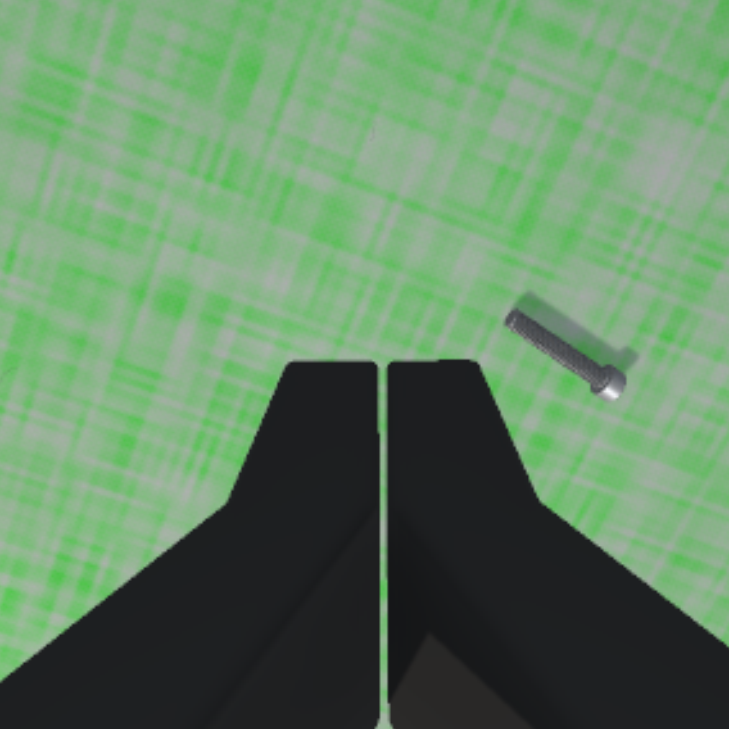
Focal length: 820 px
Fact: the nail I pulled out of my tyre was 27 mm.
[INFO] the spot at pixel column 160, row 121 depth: 168 mm.
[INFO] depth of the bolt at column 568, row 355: 184 mm.
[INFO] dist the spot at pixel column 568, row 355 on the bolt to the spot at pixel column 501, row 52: 68 mm.
